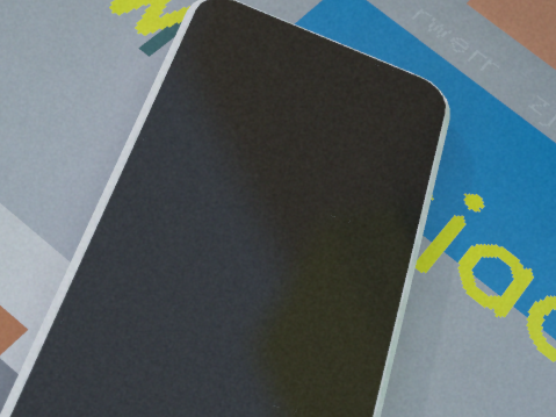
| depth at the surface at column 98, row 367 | 22 centimetres. |
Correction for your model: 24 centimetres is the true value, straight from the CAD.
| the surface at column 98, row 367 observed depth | 24 centimetres. |
